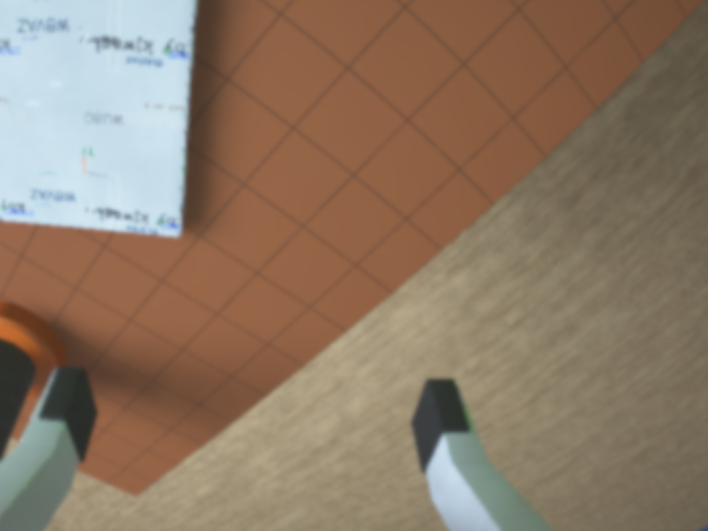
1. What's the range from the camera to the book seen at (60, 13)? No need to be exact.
8 in
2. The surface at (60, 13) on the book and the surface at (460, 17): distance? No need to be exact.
8 in
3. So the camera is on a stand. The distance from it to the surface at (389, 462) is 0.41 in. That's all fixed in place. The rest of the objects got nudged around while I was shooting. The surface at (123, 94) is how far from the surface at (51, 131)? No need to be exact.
2 in
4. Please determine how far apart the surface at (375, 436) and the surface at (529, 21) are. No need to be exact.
69 in
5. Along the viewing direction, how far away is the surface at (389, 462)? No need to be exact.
It looks closer to 77 in, so I'd double-check that 0.41 in.
